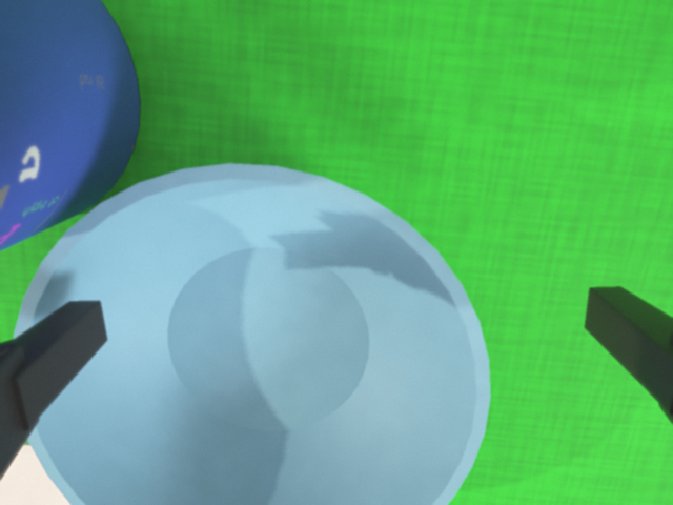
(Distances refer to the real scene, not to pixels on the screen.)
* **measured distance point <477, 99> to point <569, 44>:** 1 inch.
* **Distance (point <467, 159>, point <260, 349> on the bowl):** 3 inches.
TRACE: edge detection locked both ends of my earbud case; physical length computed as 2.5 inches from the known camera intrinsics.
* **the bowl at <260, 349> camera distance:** 5.8 inches.
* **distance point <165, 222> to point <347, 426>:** 3 inches.
